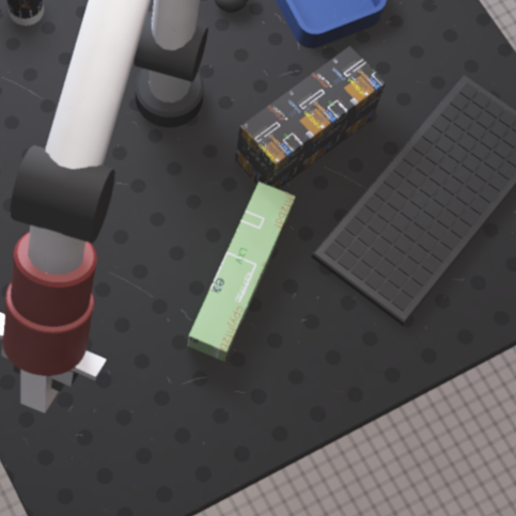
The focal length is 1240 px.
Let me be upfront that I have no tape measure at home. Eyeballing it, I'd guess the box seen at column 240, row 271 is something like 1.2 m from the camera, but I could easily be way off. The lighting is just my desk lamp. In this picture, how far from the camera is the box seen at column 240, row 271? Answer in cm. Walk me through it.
Physical span ≈ 4.6 cm
Edge pixels: (222, 262), (260, 279)
Span in pixels = sqrt((260 - 222)^2 + (279 - 262)^2) = 42 px
Depth = focal length * physical span / span in pixels = 1240 * 4.6 / 42 = 135.8 cm
